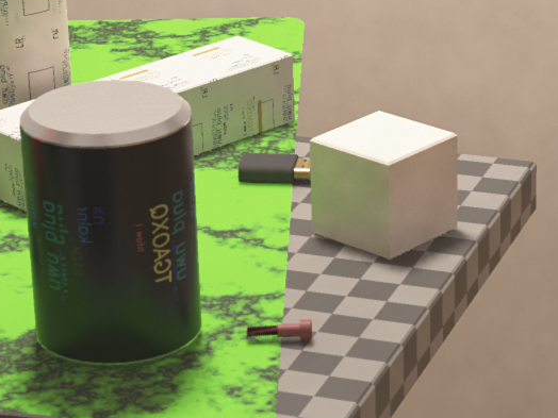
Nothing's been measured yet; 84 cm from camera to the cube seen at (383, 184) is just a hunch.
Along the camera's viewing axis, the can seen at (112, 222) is 100.1 cm out.
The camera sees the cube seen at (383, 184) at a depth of 111.6 cm.
